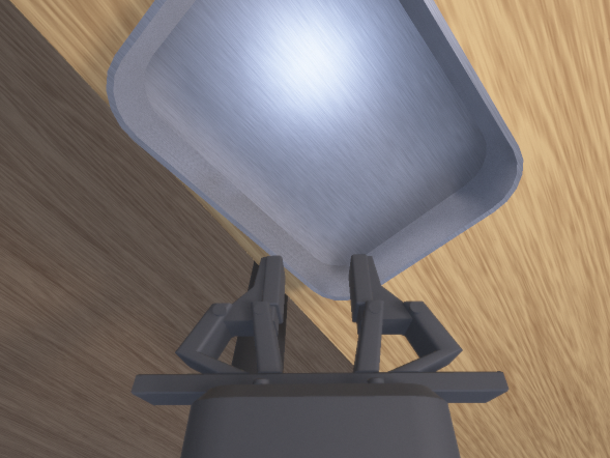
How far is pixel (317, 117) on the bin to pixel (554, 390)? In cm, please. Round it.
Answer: Going straight from pixel (317, 117) on the bin to pixel (554, 390) covers 62 cm.
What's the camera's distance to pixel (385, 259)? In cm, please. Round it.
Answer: Pixel (385, 259) sits 38 cm from the camera.
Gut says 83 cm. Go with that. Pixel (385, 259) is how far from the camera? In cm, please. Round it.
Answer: The range from the camera to pixel (385, 259) is 38 cm.
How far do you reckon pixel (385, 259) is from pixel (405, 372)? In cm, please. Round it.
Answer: Pixel (385, 259) and pixel (405, 372) are 28 cm apart.
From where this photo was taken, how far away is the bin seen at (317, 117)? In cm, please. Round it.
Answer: The bin seen at (317, 117) has a depth from the camera of 33 cm.
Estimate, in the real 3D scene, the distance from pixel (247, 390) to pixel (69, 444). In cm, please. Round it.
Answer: The segment joining pixel (247, 390) and pixel (69, 444) has a length of 262 cm.
